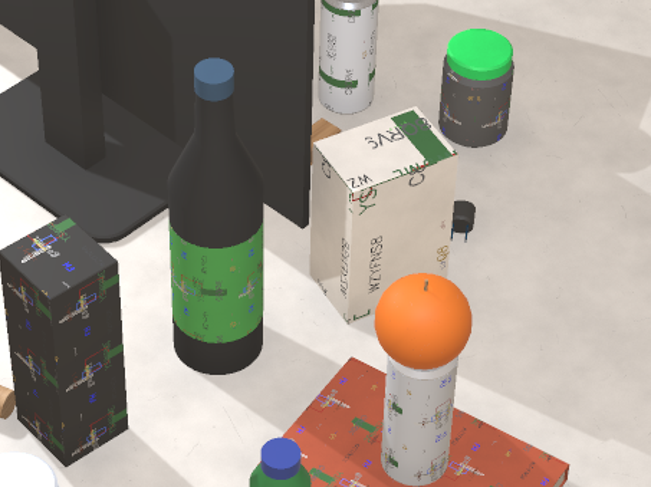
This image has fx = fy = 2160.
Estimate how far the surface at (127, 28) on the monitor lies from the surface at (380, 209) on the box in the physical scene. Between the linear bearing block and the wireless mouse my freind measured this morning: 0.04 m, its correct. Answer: 0.27 m
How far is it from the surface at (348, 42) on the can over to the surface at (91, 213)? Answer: 0.28 m
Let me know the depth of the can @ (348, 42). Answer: 1.97 m
